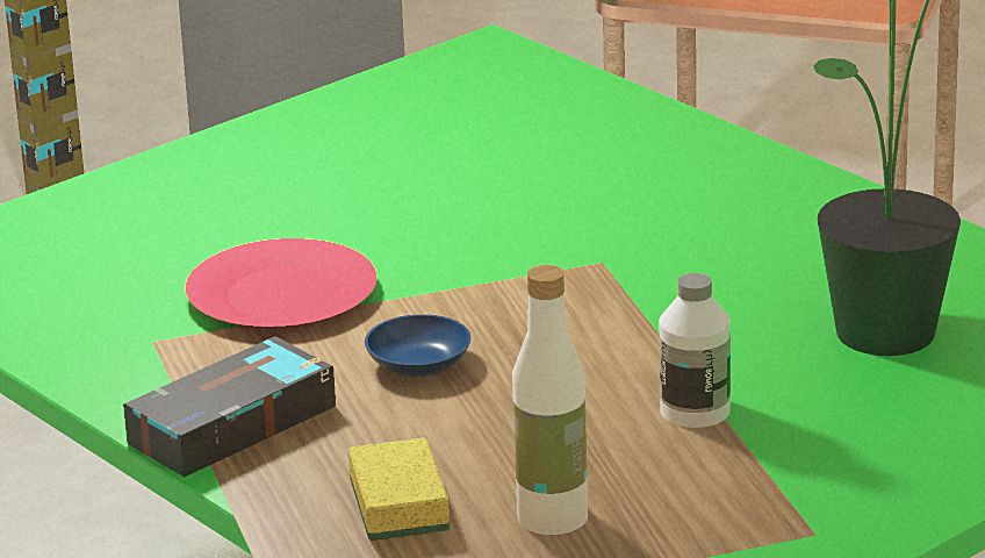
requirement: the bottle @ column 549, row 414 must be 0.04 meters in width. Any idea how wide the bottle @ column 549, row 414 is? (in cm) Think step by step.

Depth ≈ 257.4 cm
Endpoints: (514, 400), (585, 398)
Span in the image = √((585 − 514)² + (400 − 398)²) = 71 px
Focal length ≈ 3130 px
Physical span = depth × span in the image ÷ focal length = 257.4 × 71 ÷ 3130 = 5.8 cm
